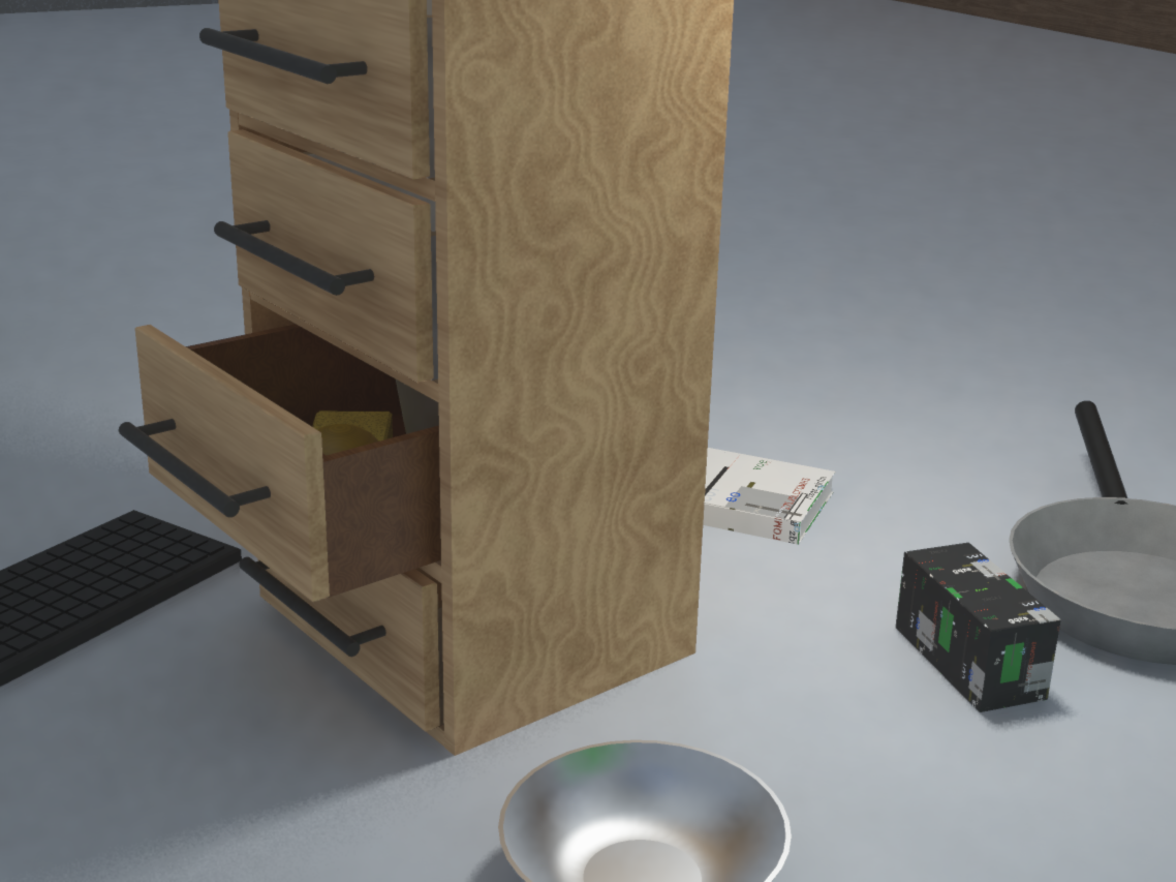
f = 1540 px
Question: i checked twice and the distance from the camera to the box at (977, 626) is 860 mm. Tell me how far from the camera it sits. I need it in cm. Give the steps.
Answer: Depth = 86.0 cm (as stated)
There's nothing to calculate: the depth is 86.0 cm.
